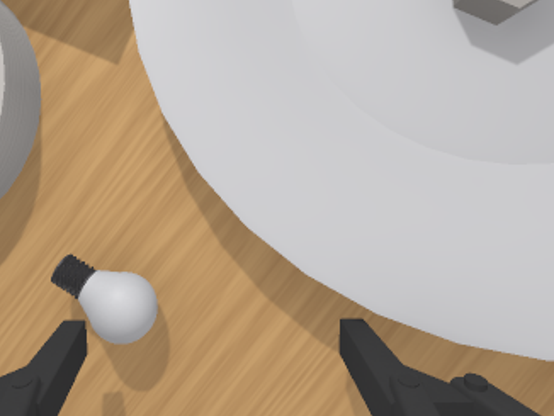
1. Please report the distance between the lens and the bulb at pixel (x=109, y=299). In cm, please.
13.3 cm.
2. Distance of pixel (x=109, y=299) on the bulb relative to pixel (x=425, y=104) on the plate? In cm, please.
12.2 cm.
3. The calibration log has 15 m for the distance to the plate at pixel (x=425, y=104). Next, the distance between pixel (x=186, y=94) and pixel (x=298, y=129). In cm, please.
3.9 cm.
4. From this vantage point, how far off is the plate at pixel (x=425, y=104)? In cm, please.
That 15 m doesn't fit this picture. I'd estimate 15.2 cm.
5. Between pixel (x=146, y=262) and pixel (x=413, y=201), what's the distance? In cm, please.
9.3 cm.
